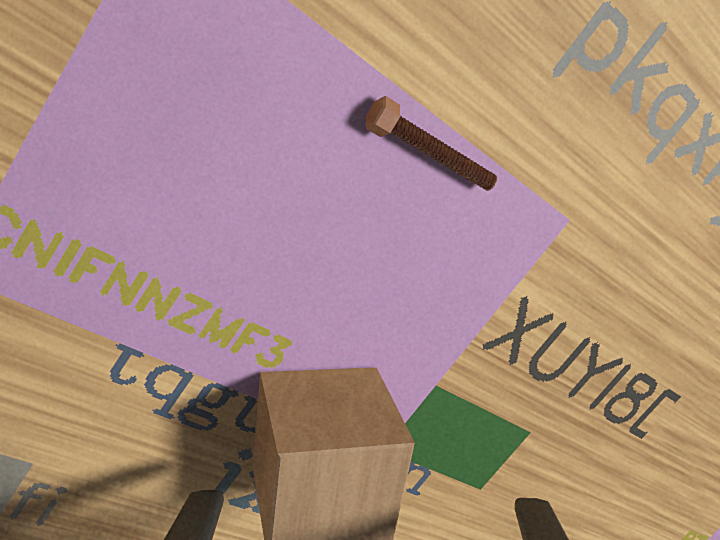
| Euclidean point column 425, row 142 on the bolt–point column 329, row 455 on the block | 6.4 cm |
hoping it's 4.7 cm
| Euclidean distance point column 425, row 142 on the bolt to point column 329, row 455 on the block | 6.4 cm |
